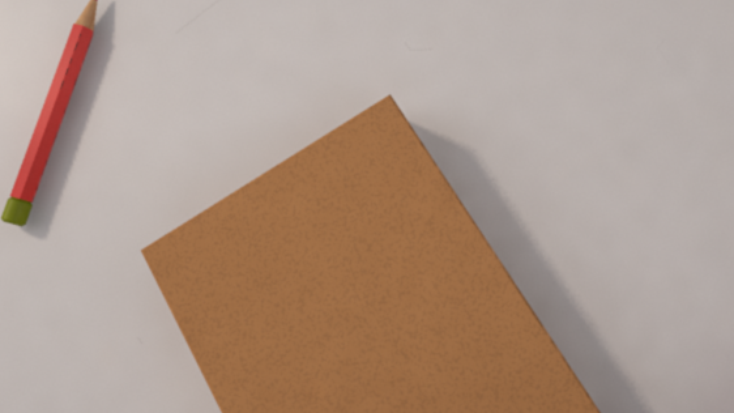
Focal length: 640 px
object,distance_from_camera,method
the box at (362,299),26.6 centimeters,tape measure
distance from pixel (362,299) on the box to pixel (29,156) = 19 centimeters
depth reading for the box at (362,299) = 26.6 centimeters
